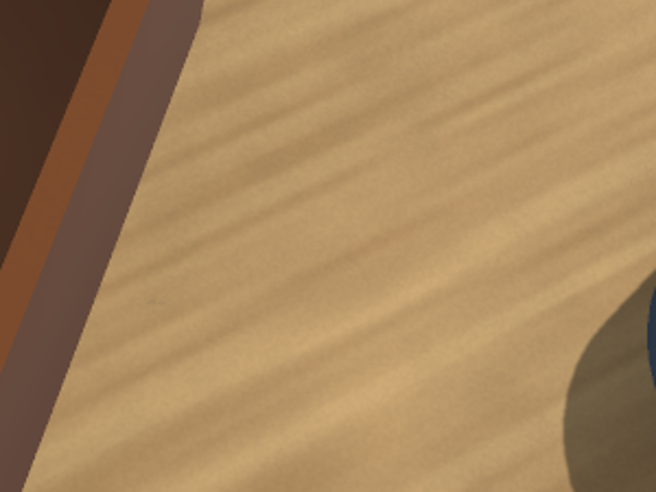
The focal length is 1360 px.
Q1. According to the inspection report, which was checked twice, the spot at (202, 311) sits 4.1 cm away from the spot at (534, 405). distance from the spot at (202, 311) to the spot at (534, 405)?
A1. 4.1 cm

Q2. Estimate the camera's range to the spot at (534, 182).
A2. 17.2 cm

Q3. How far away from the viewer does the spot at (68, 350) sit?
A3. 15 cm

